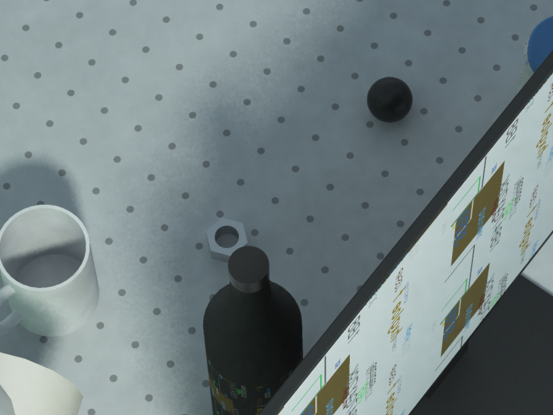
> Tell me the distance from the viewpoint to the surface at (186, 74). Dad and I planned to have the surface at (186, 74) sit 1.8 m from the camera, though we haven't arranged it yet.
2.3 m
